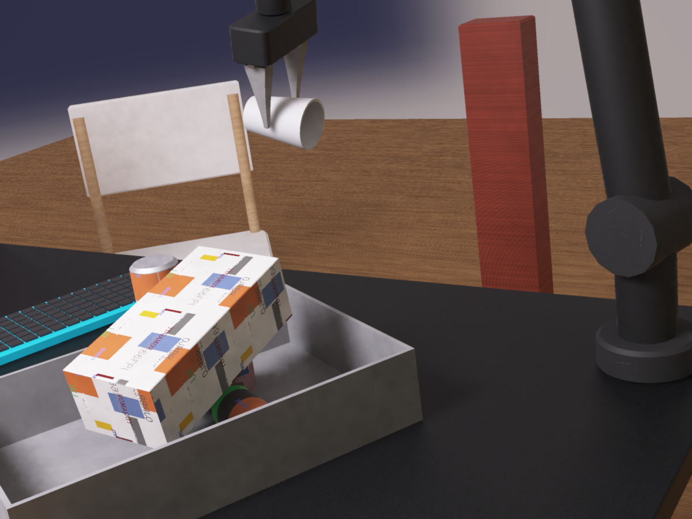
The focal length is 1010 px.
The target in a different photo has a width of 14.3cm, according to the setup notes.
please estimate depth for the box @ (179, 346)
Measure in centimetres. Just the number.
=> 86.9
